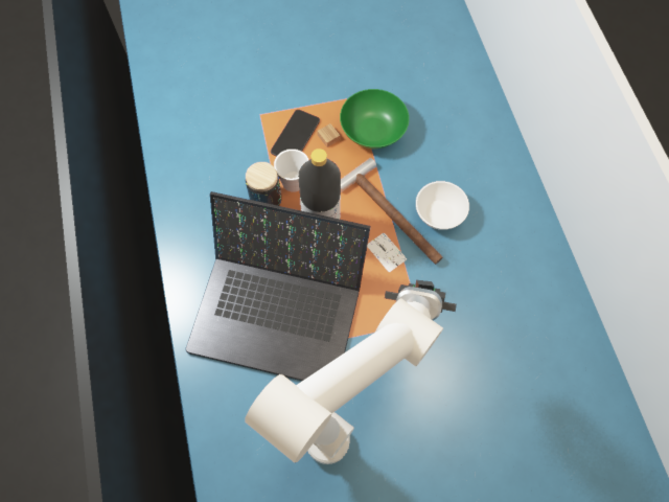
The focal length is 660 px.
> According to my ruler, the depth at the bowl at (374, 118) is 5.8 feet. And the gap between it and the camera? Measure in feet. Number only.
5.8
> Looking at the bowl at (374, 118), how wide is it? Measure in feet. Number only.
0.6
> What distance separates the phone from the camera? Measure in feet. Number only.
5.7
